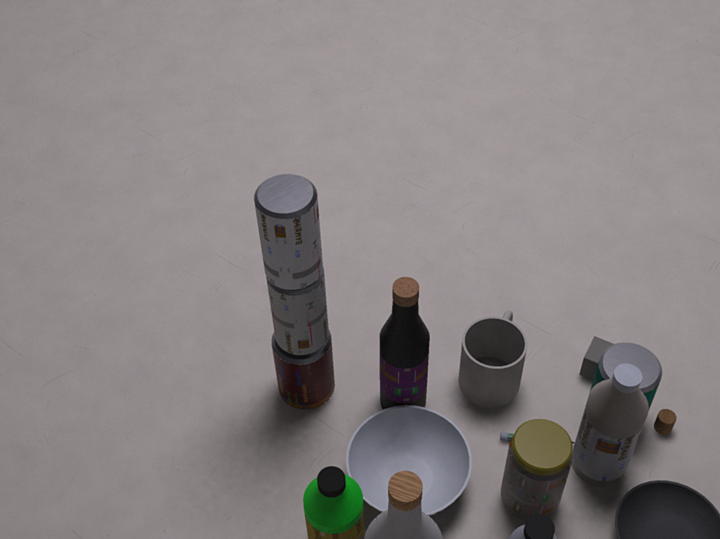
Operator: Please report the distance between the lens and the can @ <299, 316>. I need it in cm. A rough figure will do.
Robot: 109
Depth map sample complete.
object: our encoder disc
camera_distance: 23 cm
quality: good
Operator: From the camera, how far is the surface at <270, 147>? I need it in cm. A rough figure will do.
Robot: 156
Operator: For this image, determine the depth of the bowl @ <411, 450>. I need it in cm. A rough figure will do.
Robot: 118
